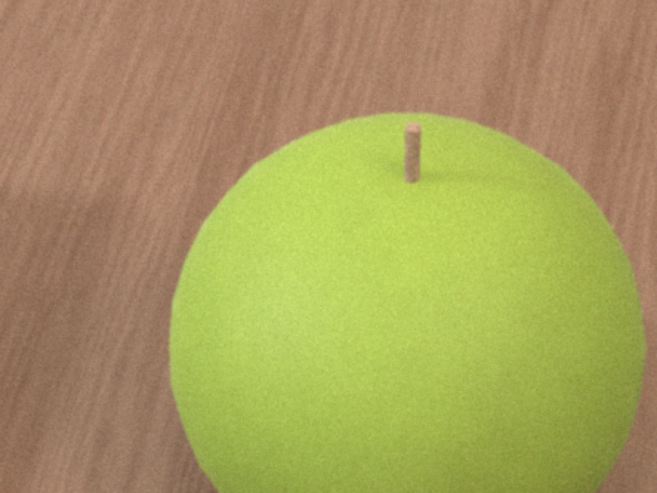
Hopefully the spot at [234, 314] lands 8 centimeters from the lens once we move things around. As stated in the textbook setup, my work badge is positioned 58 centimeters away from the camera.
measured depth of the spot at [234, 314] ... 44 centimeters
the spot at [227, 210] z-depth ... 45 centimeters
